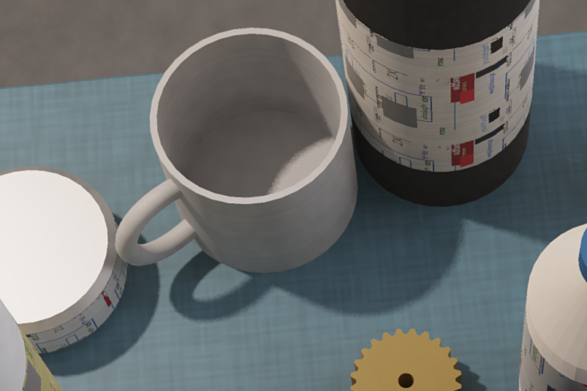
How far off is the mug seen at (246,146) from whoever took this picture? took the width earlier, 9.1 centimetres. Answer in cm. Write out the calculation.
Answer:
True size ≈ 9.1 cm (from the question)
Opposite edges: (153, 144), (353, 156)
Size in the image = √((353 - 153)² + (156 - 144)²) = 200 px
Focal length ≈ 1730 px
Depth = focal length · true size / size in the image = 1730 · 9.1 / 200 = 78.7 cm
